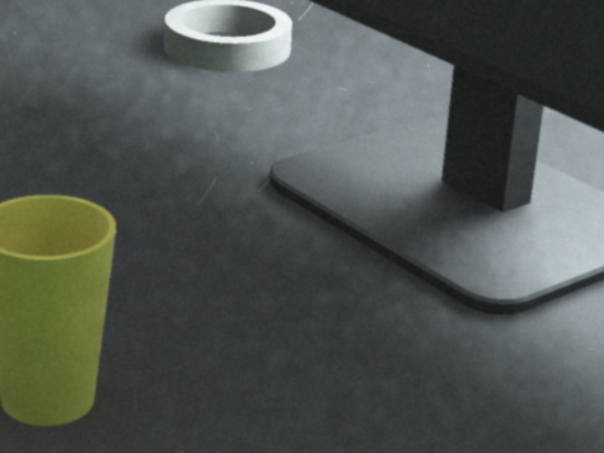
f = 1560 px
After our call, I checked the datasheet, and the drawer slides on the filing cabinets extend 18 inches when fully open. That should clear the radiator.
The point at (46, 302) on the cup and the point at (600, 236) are 15 inches apart.
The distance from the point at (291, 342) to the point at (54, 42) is 19 inches.
